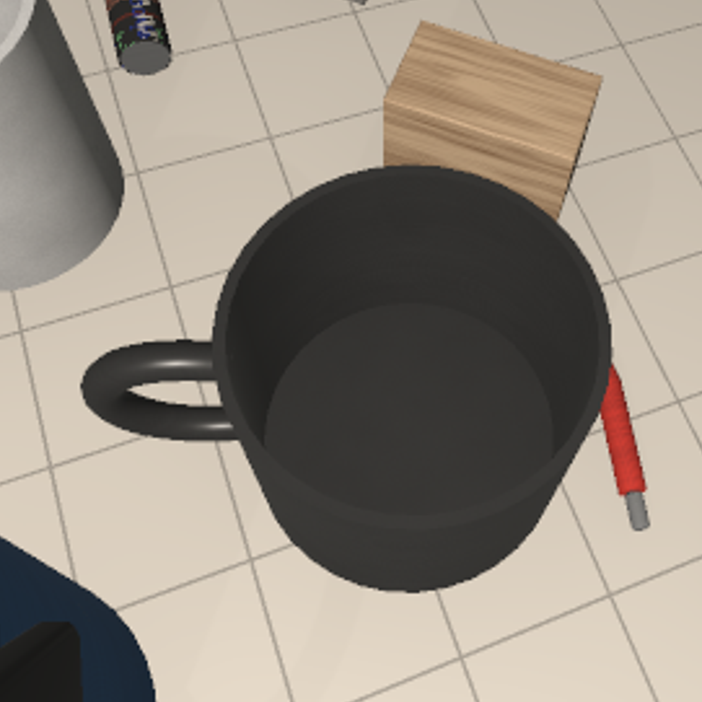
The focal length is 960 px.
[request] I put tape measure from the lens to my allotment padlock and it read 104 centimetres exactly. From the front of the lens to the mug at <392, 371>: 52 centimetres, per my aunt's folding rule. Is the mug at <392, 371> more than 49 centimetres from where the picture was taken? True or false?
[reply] True.
